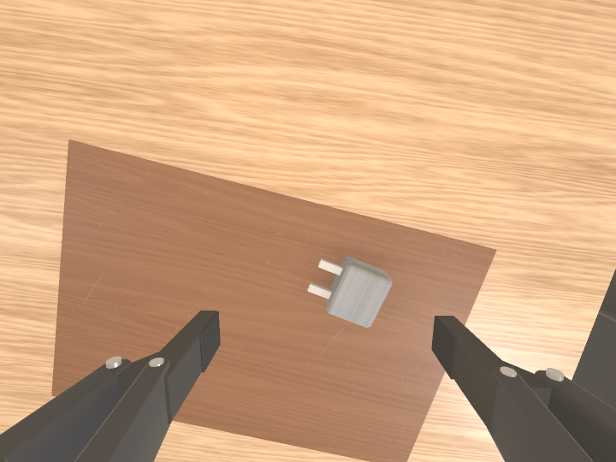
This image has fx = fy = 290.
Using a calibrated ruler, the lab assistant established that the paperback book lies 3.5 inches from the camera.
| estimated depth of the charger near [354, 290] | 8.7 inches |
